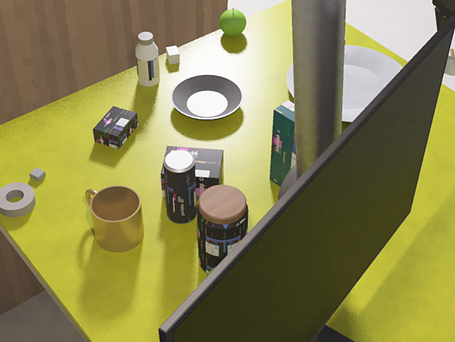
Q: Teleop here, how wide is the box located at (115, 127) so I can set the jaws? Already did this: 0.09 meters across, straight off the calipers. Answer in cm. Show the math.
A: Actual size ≈ 9.0 cm (given)
There's nothing to calculate: the width is 9.0 cm.
